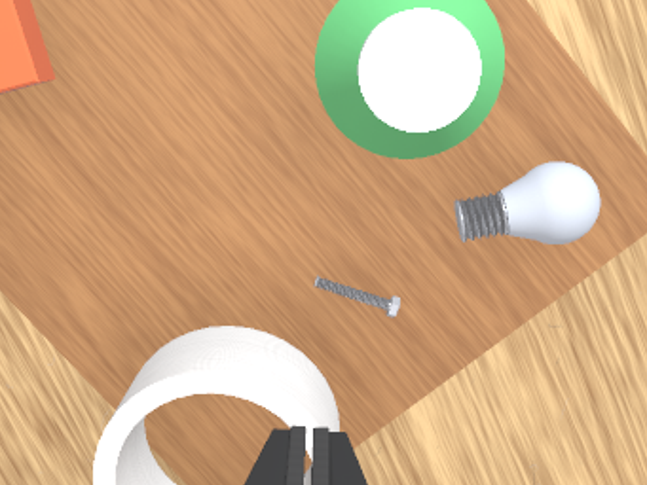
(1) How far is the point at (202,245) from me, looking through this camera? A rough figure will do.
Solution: roughly 34 cm
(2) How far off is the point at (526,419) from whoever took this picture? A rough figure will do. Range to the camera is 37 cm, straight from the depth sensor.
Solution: 37 cm
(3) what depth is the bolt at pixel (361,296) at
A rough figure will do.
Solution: roughly 35 cm
